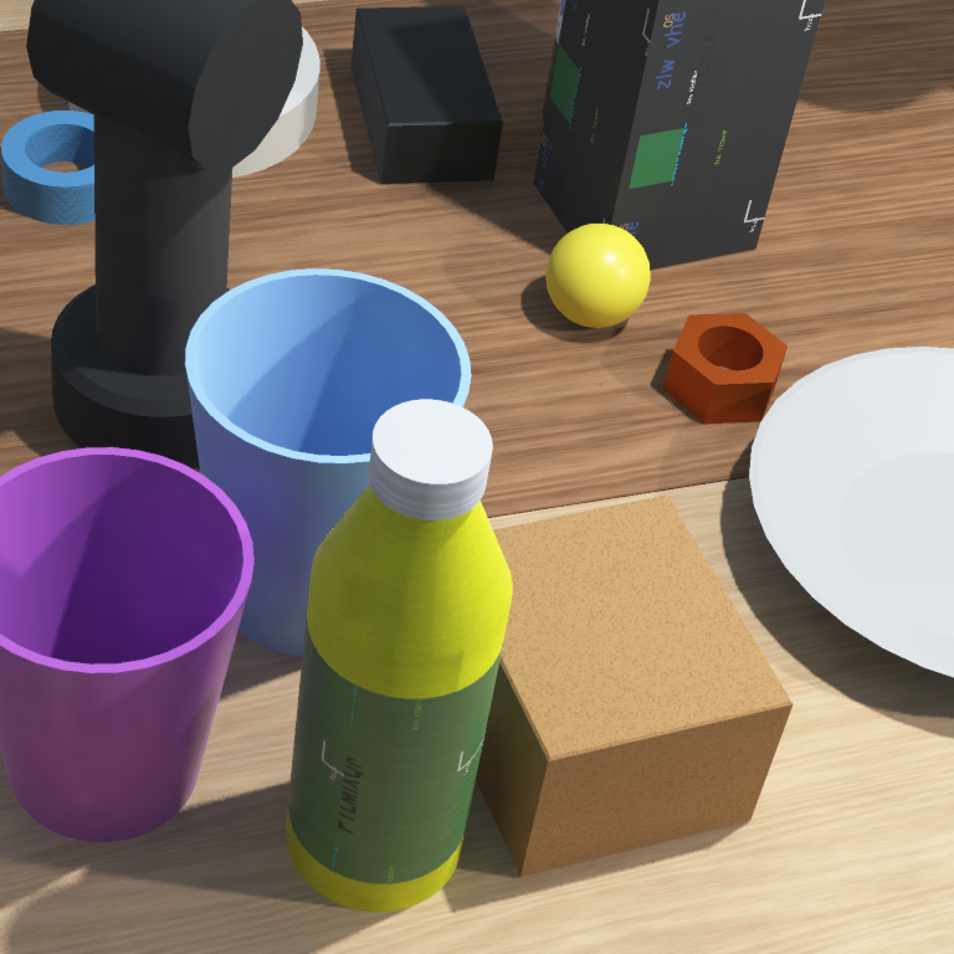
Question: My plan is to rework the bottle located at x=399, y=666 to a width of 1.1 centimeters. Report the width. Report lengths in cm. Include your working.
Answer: Depth ≈ 56.6 cm
Edge pixels: (303, 645), (497, 665)
Size in pixels = √((497 - 303)² + (665 - 645)²) = 195 px
Focal length ≈ 2110 px
True size = depth × size in pixels / focal length = 56.6 × 195 / 2110 = 5.2 cm
